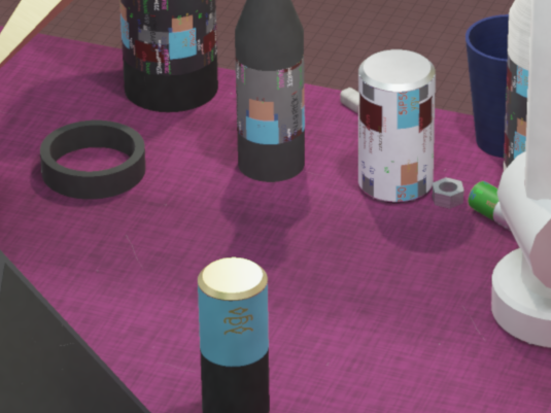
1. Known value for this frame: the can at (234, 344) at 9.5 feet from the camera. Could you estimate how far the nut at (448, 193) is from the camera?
Roughly 10.9 feet.
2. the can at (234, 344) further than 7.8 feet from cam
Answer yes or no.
Yes.
